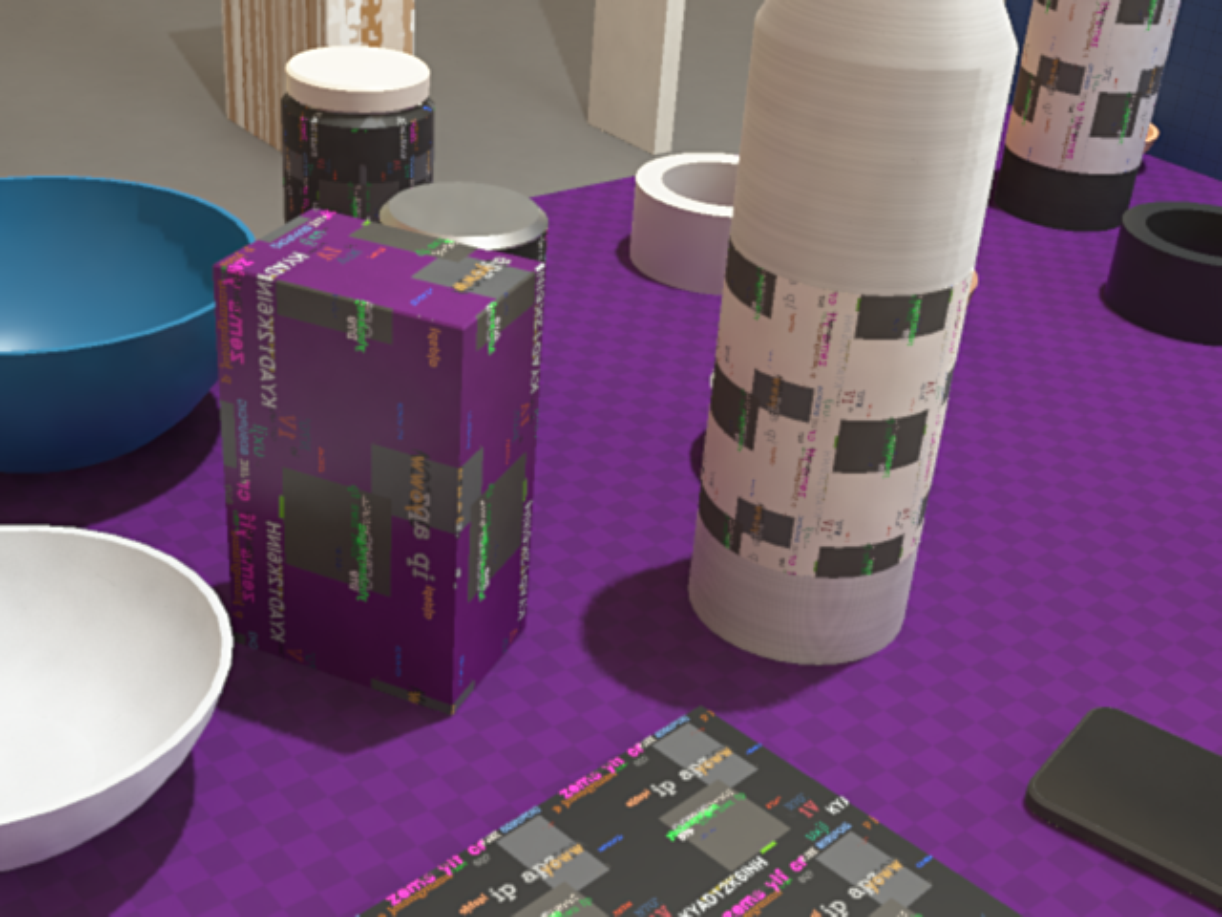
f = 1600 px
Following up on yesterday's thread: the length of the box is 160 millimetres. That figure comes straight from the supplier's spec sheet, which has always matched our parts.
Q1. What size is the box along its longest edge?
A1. The overall length of the box works out to 160 millimetres.

